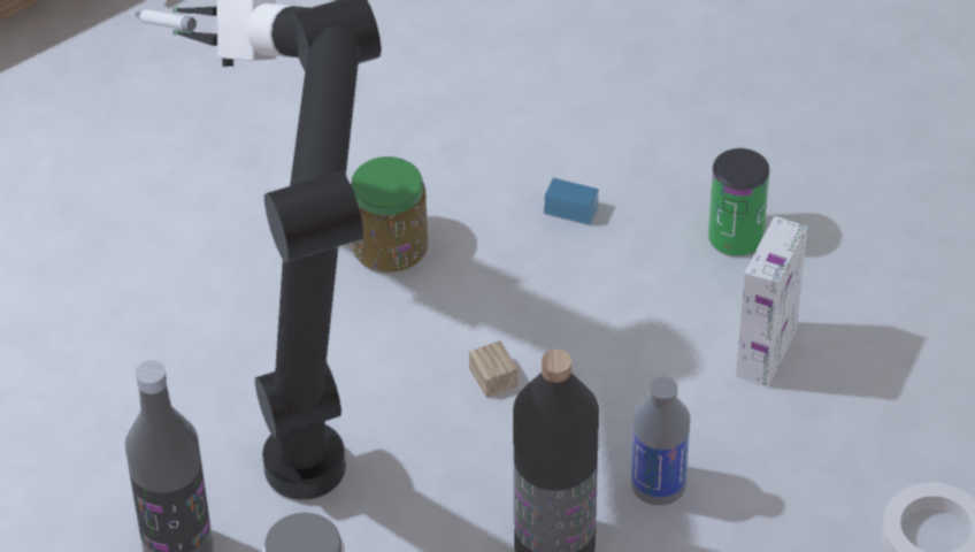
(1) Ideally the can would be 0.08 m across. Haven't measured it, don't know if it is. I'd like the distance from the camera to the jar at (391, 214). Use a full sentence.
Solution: Along the camera's viewing axis, the jar at (391, 214) is 3.3 m out.
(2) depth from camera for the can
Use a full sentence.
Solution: The can sits 3.31 m from the camera.
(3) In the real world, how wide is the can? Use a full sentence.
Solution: Width-wise, the can comes in at 0.06 m.
